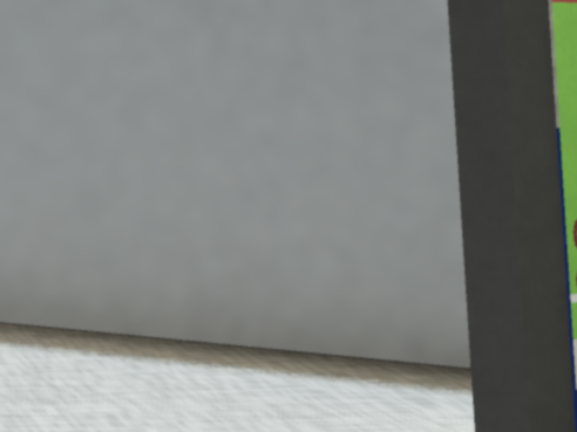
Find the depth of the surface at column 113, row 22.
62.8 centimeters
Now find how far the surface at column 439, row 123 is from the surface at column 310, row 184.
3.8 centimeters
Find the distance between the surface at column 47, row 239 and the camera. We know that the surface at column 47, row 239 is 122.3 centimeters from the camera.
122.3 centimeters
